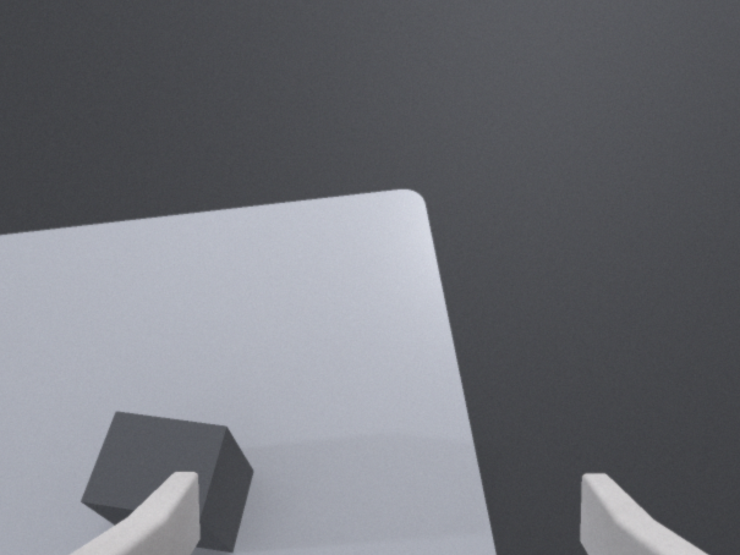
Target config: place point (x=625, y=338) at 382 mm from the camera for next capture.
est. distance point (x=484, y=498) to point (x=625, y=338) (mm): 116
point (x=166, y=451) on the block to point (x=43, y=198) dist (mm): 234
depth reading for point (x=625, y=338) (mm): 355
